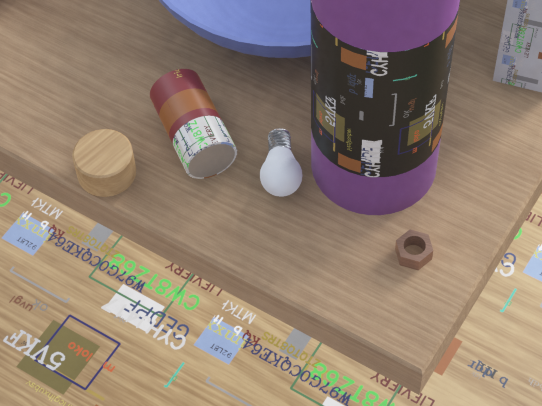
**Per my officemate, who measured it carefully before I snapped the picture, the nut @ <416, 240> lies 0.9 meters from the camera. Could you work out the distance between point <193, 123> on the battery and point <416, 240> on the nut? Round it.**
About 0.18 meters

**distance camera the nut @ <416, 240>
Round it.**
0.9 meters

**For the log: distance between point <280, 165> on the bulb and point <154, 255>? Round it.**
About 0.9 meters

